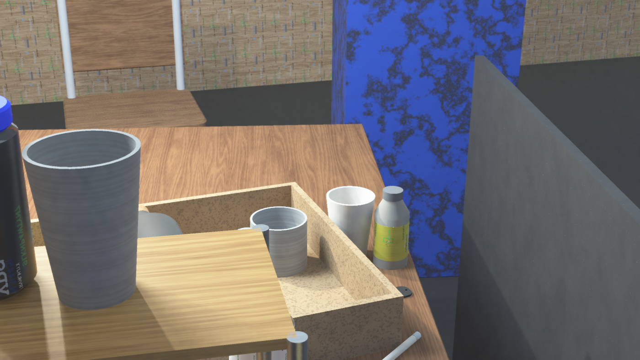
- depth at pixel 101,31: 116 inches
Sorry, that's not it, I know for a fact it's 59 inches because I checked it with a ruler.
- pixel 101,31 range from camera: 59 inches
